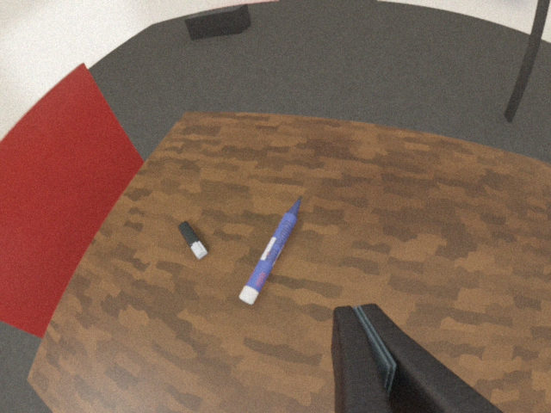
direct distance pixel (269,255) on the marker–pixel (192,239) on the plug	0.09 m
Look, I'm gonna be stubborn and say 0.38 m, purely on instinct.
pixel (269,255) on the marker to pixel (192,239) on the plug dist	0.09 m
